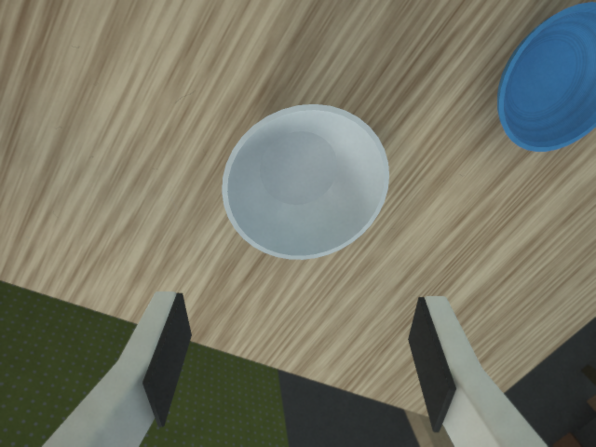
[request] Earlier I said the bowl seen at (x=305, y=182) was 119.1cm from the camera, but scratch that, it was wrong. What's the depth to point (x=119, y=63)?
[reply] The range from the camera to point (x=119, y=63) is 20.8cm.
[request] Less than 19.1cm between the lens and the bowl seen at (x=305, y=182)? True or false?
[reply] false
